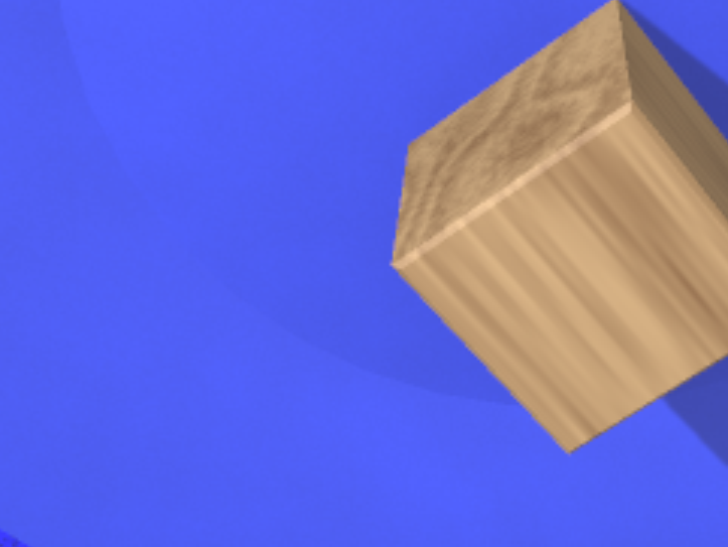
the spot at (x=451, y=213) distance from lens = 0.201 meters
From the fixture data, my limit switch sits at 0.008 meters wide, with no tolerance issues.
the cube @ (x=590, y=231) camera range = 0.196 meters
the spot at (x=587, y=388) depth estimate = 0.208 meters
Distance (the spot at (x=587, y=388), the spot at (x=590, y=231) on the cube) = 0.024 meters
